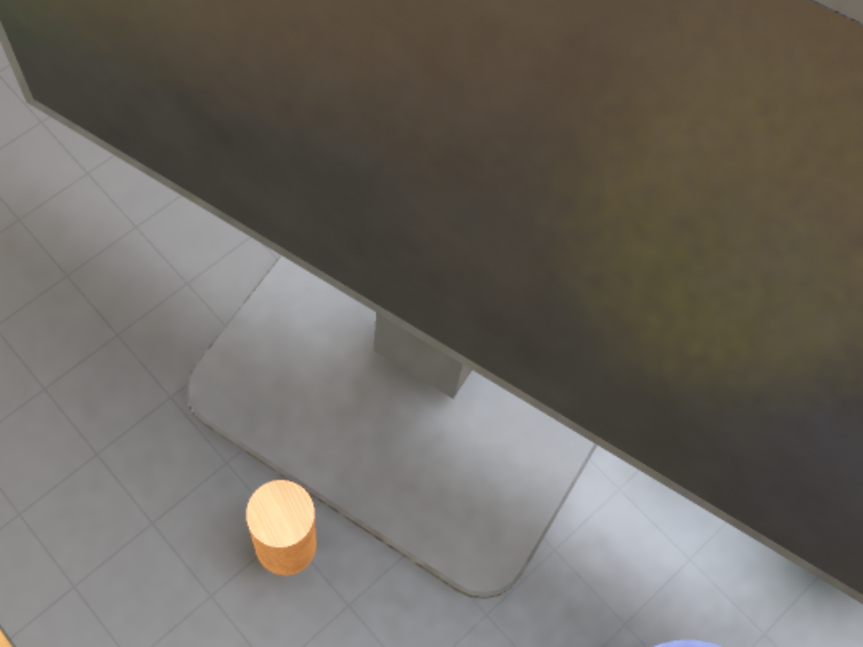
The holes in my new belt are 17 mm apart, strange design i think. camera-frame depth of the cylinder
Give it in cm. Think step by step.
True span ≈ 3.1 cm
Edge pixels: (250, 529), (314, 525)
Span in the image = √((314 − 250)² + (529 − 525)²) = 64 px
Focal length ≈ 1080 px
Distance from the camera = focal length × true span ÷ span in the image = 1080 × 3.1 ÷ 64 = 52.3 cm
